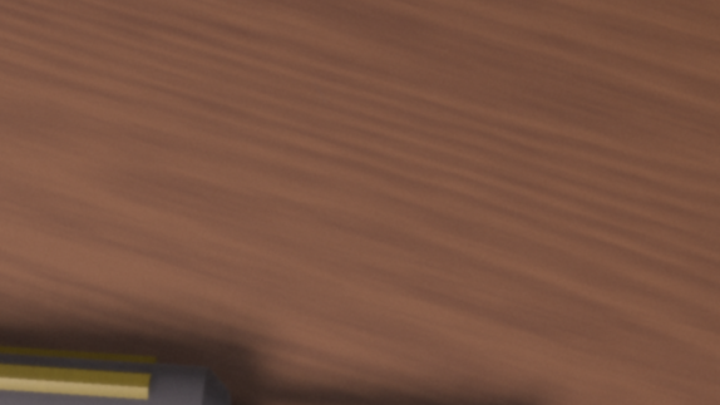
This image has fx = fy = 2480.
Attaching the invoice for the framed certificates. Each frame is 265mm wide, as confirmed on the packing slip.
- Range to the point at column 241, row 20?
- ~338mm
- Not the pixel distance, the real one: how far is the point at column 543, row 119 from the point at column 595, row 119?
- ~7mm
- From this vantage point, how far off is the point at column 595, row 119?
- ~336mm
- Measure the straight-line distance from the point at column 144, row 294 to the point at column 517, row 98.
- ~57mm
